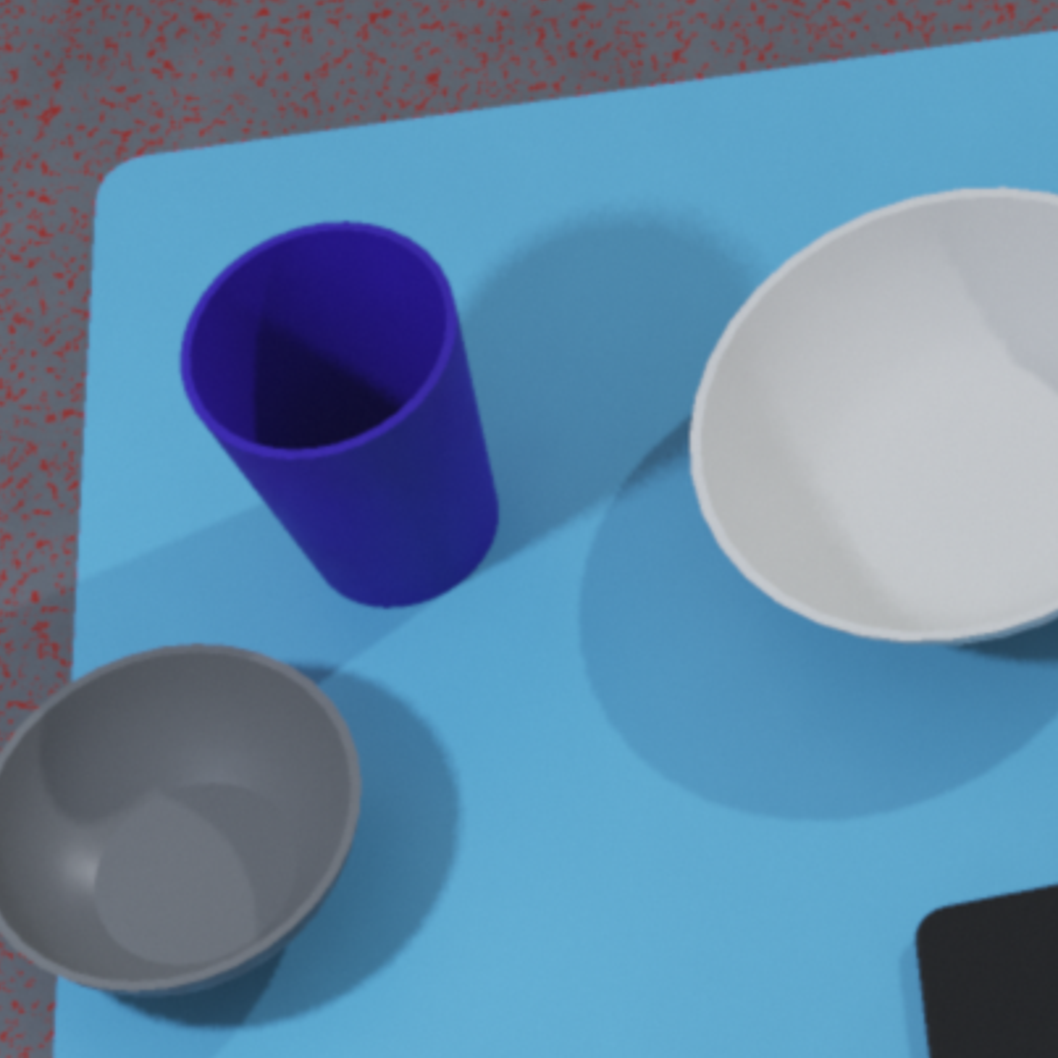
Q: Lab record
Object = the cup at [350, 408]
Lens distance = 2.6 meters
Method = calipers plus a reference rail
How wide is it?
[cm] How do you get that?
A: Depth ≈ 260.0 cm (given)
Endpoints: (220, 446), (474, 390)
Size in the image = √((474 - 220)² + (446 - 390)²) = 260 px
Focal length ≈ 9050 px
True size = depth × size in the image / focal length = 260.0 × 260 / 9050 = 7.5 cm
